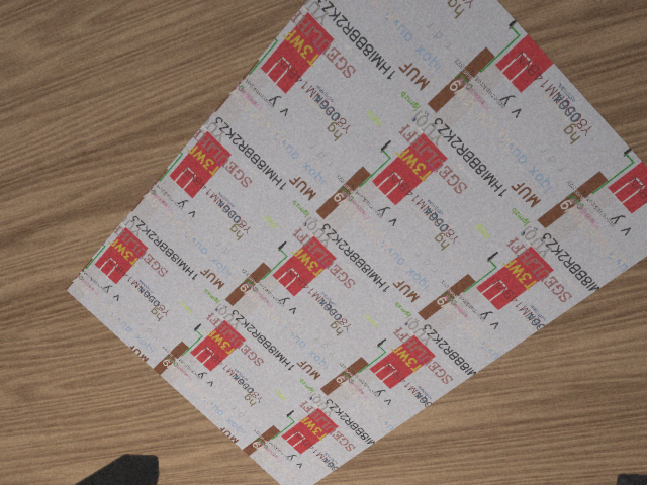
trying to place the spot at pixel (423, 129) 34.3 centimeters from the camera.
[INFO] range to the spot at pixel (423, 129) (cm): 27.1
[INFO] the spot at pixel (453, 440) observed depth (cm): 33.1
